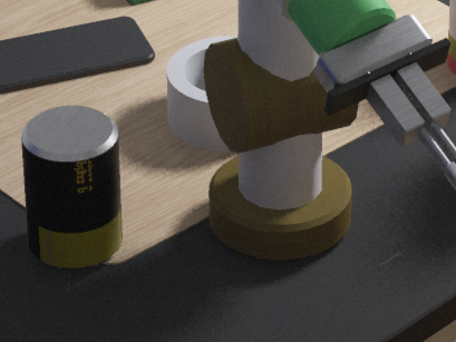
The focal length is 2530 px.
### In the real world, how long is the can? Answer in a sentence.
I'd put the can at 0.13 m.

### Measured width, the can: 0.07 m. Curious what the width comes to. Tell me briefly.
0.07 m

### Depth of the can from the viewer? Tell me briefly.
1.84 m from the camera.

